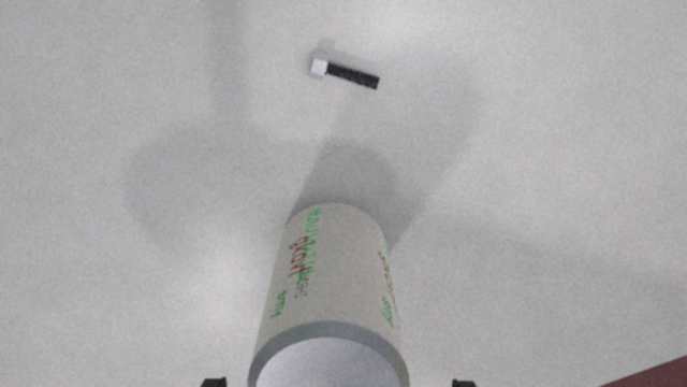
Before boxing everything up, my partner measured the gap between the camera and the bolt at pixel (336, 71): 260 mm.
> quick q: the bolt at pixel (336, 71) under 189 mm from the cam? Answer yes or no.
No.
